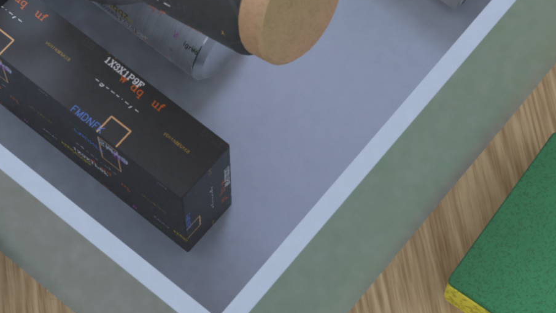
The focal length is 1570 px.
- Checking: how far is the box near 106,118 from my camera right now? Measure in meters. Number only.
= 0.86
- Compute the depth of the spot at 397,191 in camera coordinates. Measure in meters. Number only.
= 0.799
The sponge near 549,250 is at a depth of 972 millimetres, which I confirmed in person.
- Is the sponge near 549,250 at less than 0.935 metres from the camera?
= No.
